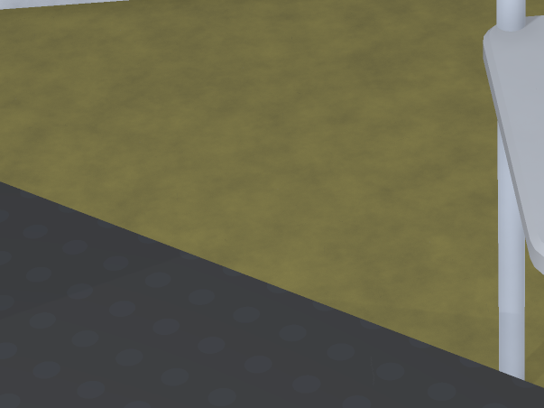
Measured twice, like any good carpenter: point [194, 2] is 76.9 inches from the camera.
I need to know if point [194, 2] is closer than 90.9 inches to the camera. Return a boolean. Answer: True
